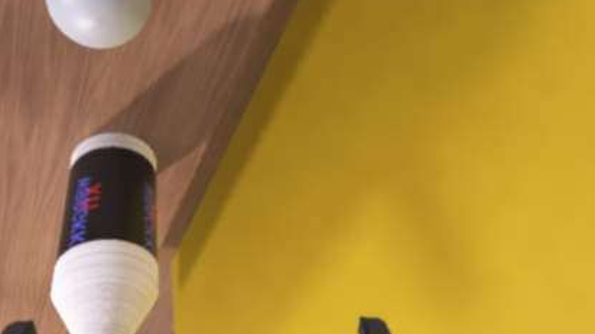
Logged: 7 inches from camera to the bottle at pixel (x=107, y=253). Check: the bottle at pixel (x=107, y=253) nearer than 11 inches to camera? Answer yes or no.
yes
